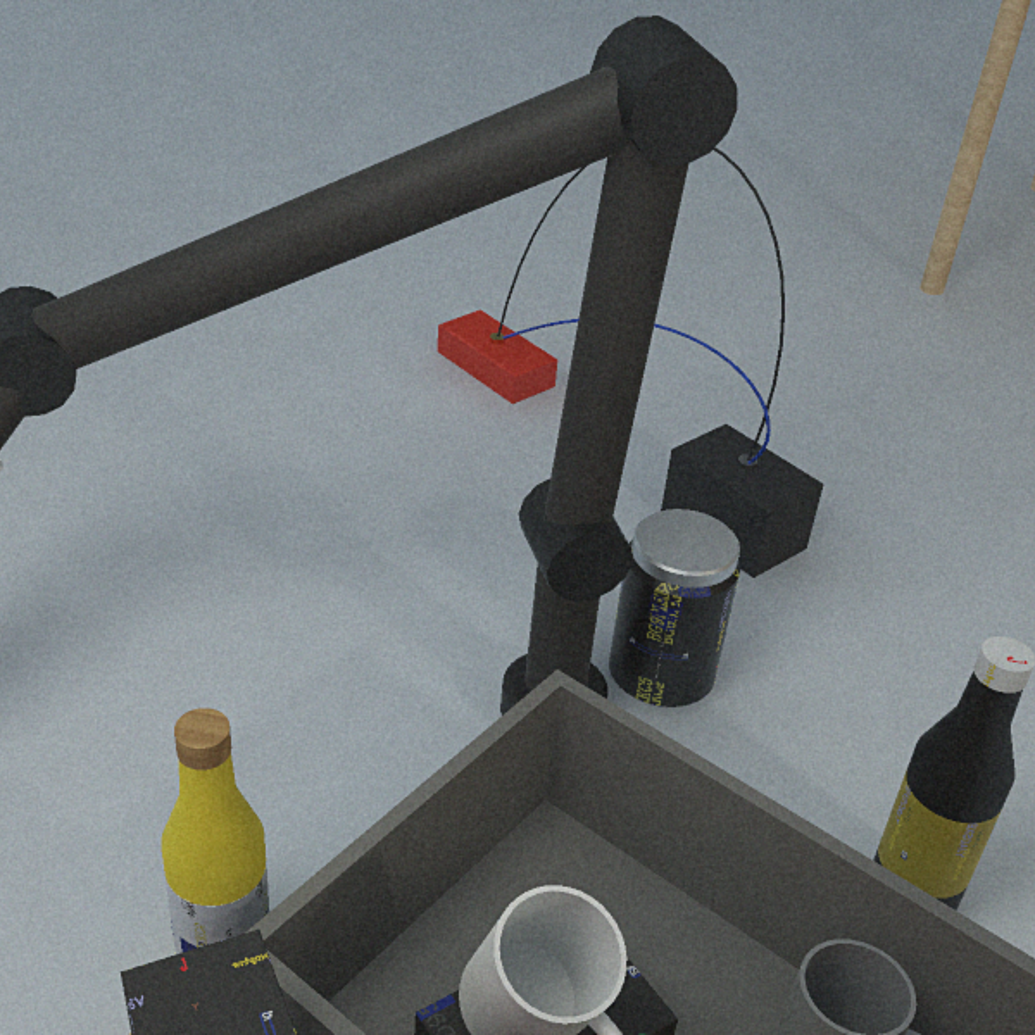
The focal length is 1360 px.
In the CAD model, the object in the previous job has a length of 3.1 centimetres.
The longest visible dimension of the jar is 15.6 centimetres.
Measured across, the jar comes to 8.2 centimetres.
